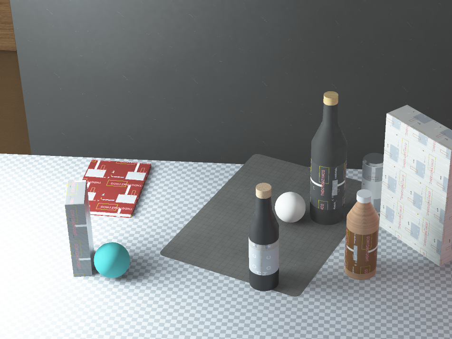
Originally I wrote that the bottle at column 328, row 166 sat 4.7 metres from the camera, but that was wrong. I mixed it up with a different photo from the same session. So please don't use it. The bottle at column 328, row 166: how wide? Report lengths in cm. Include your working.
Depth ~ 244.7 cm
Endpoints: (310, 157), (346, 158)
Span in the image = sqrt((346 - 310)**2 + (158 - 157)**2) = 36 px
Focal length ~ 1160 px
Real span = depth * span in the image / focal length = 244.7 * 36 / 1160 = 7.6 cm
